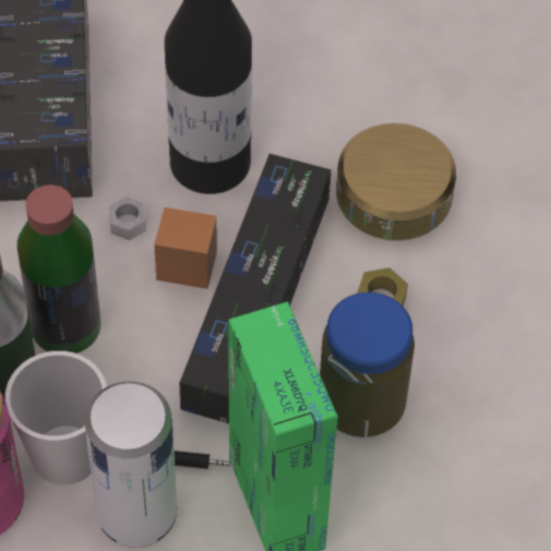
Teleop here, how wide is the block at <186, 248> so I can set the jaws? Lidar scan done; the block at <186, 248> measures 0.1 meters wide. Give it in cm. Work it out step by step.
Physical size = 10.0 cm (as stated)
No estimate is needed, so the answer is 10.0 cm.
